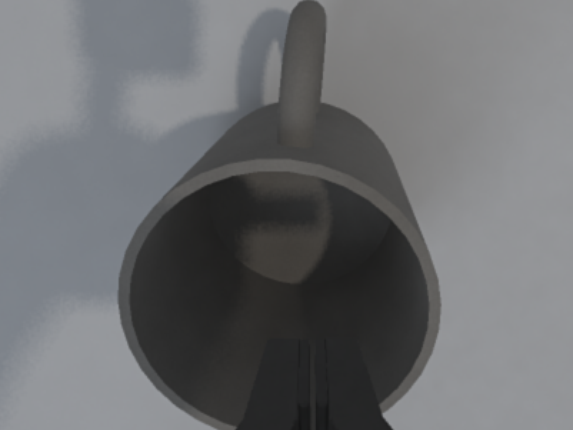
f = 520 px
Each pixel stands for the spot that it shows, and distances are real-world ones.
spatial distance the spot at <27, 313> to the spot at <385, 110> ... 19cm
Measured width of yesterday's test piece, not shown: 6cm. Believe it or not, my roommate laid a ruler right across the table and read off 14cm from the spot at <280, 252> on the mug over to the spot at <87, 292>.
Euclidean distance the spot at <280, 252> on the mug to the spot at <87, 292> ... 14cm
